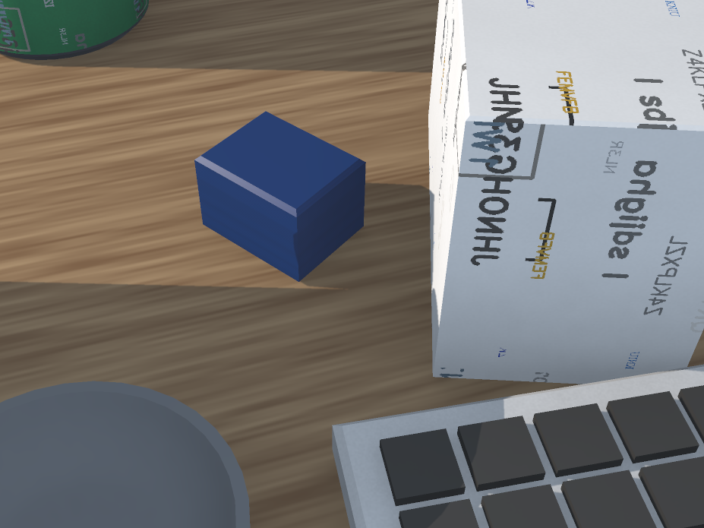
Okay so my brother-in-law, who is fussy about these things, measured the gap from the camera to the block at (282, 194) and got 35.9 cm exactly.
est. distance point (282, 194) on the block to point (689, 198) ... 15.2 cm
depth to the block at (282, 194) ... 35.9 cm
